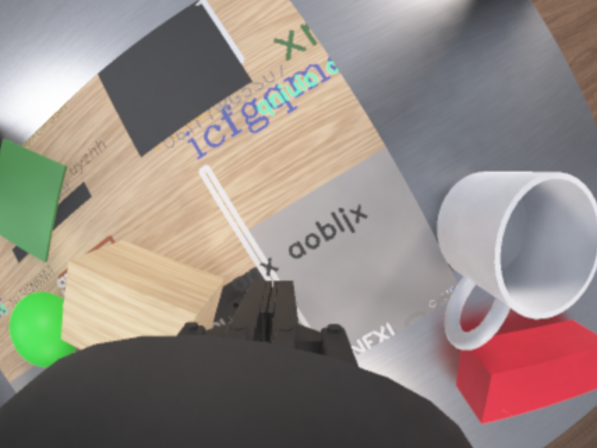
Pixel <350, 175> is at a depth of 220 mm.
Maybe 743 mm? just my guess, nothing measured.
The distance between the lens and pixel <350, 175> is 220 mm.
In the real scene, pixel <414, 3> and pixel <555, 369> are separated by 268 mm, point to point.
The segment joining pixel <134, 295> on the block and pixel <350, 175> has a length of 144 mm.
